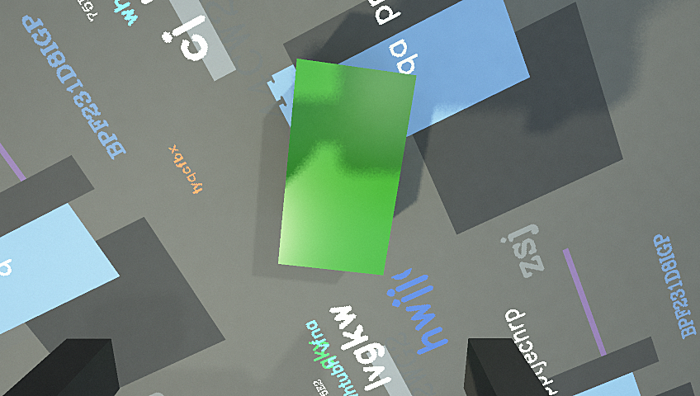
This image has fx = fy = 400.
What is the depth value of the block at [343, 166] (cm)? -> Estimated at 18.7 centimetres.
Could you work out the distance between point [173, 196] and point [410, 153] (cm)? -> Just about 15.1 centimetres.
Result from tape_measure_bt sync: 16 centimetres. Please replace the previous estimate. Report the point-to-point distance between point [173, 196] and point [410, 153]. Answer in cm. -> According to the information above, 16 centimetres.
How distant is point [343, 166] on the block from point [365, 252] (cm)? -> It comes to 4.7 centimetres.
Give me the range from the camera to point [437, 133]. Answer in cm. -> That's 26 centimetres.
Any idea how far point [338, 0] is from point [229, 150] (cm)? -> 11.4 centimetres
